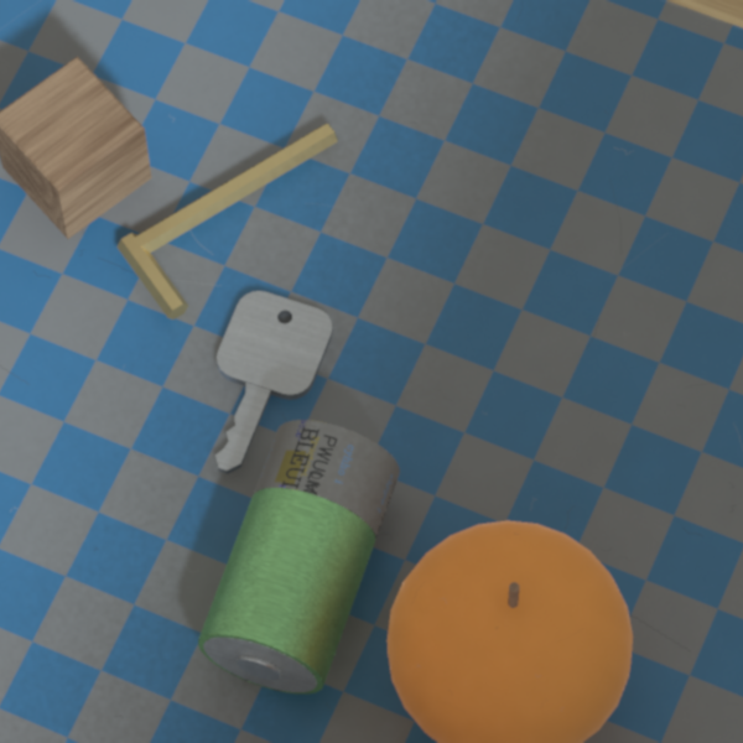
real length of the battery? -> 2.7in
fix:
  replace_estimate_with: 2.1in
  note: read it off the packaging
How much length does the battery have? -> 2.1in
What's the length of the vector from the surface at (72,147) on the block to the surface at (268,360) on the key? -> 2.4in
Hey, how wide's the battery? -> 1in
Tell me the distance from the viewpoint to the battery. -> 25.2in
